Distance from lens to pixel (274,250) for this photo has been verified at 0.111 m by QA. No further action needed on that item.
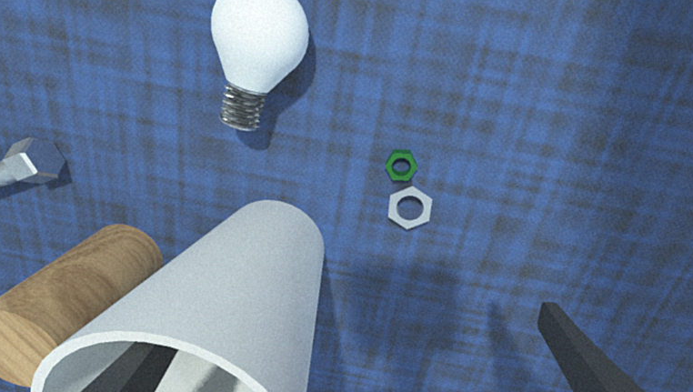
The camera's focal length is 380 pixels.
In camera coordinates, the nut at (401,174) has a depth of 0.132 m.
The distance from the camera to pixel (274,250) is 0.111 m.
